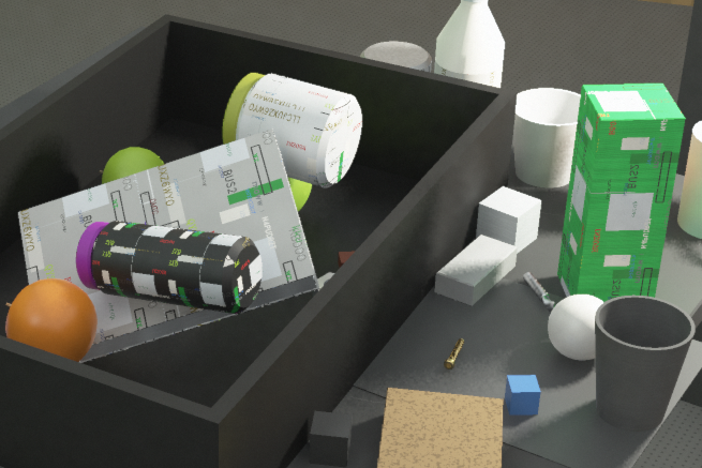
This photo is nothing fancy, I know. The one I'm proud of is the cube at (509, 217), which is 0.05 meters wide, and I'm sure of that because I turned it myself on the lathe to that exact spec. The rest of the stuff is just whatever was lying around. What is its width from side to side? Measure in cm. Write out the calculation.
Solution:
Physical size = 5.0 cm, as given
There's nothing to calculate: the width is 5.0 cm.
